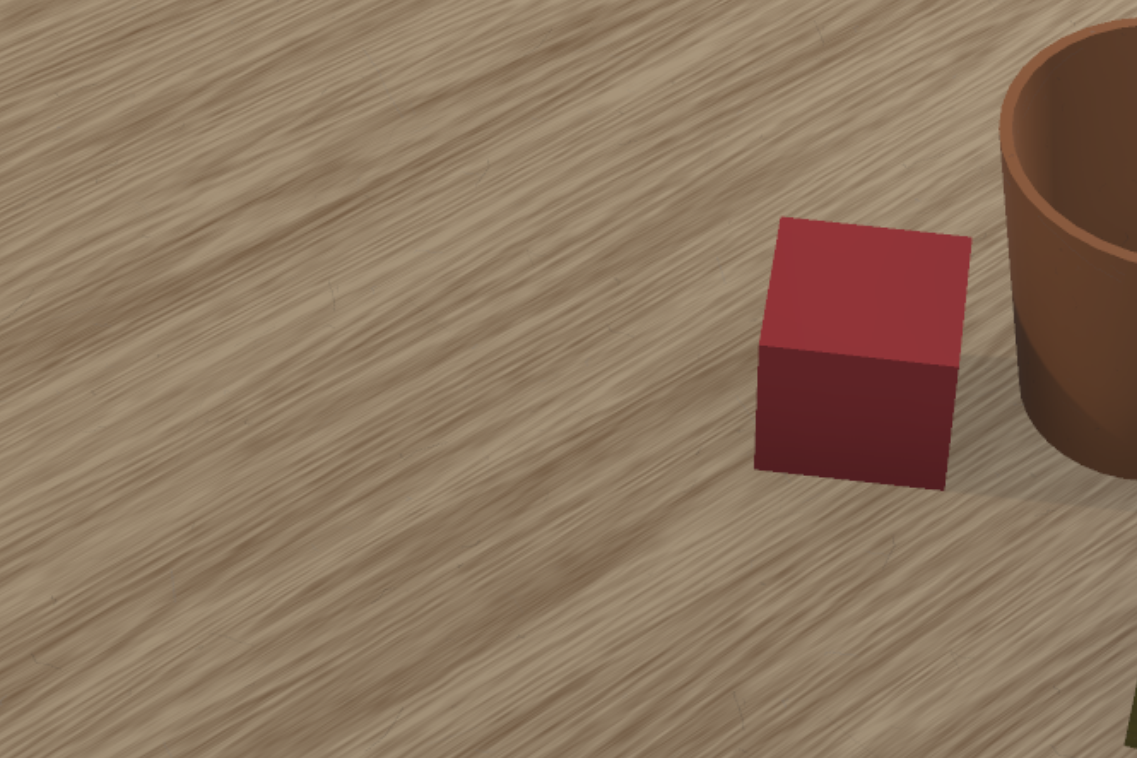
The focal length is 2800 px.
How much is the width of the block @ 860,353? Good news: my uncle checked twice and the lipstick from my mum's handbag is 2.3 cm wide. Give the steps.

Depth ≈ 65.6 cm
Edges: (759, 341), (958, 364)
Size in the image = √((958 − 759)² + (364 − 341)²) = 200 px
True size = depth × size in the image ÷ focal length = 65.6 × 200 ÷ 2800 = 4.7 cm
